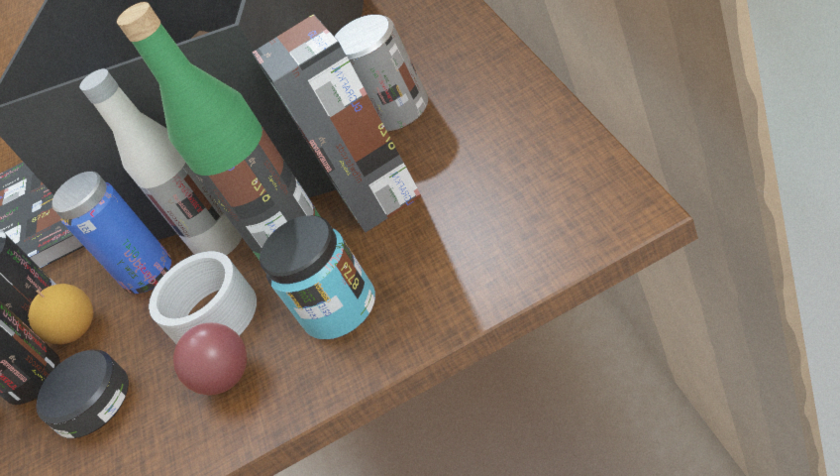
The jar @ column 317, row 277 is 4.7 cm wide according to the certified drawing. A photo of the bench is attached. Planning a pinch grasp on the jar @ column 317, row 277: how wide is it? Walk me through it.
True span ≈ 4.7 cm (as stated)
No estimate is needed, so the answer is 4.7 cm.
